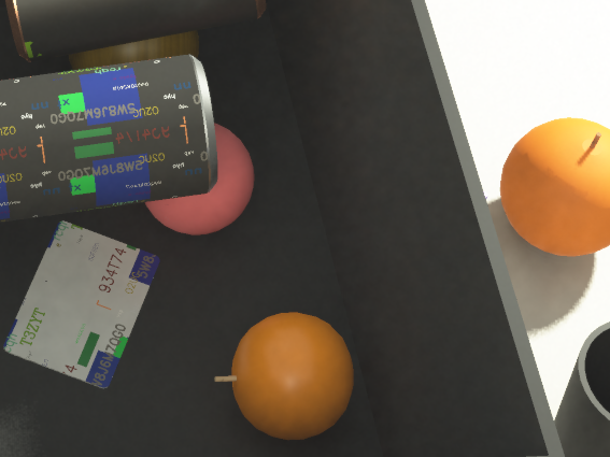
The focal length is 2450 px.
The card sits 119.4 centimetres from the camera.
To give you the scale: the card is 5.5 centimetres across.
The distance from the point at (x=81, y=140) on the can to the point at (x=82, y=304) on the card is 10.6 centimetres.
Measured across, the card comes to 5.5 centimetres.
